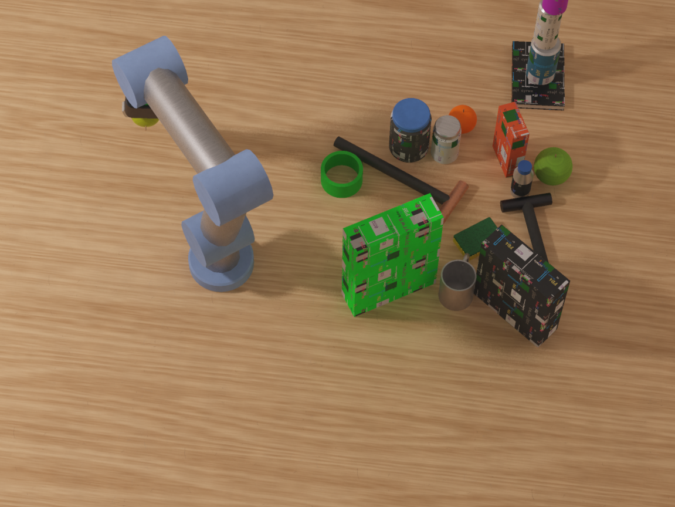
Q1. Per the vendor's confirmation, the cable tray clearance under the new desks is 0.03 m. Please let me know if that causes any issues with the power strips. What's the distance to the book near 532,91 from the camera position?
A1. ~3.87 m

